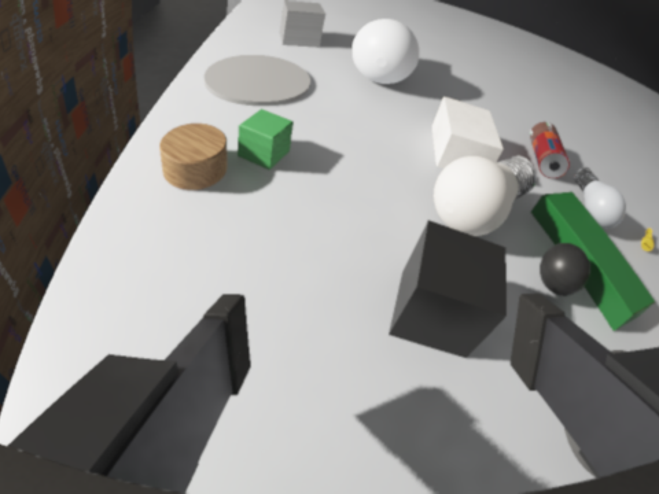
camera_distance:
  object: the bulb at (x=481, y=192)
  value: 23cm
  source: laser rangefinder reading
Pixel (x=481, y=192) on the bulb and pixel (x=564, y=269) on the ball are 7cm apart.
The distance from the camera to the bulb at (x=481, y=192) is 23cm.
